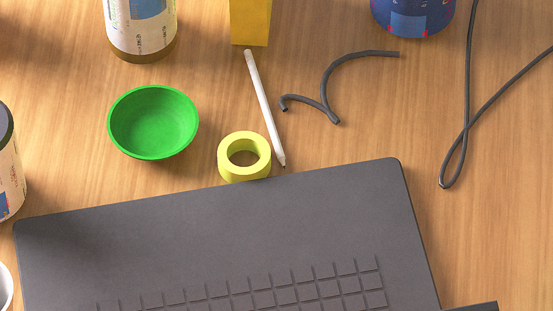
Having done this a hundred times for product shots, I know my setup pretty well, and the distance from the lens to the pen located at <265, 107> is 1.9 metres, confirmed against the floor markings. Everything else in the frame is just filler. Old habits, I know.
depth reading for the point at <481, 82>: 1.92 metres.
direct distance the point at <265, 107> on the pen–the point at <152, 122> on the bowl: 0.11 metres.
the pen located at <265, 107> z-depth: 1.9 metres.
